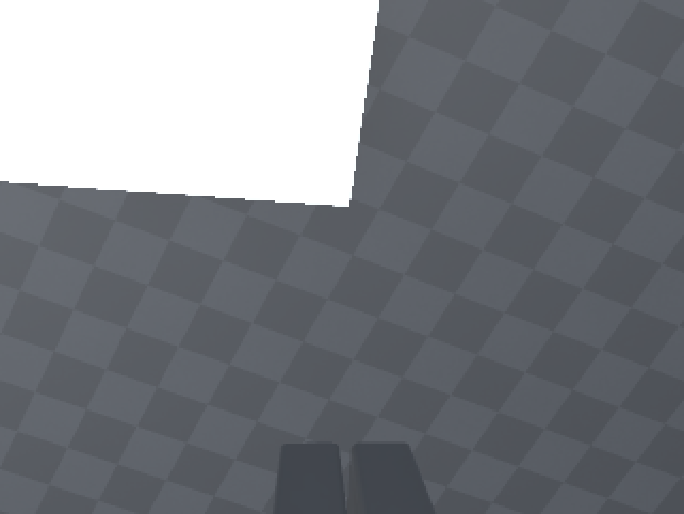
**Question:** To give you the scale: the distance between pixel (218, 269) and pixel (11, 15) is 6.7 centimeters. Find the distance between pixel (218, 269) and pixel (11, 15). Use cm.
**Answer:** 6.7 centimeters

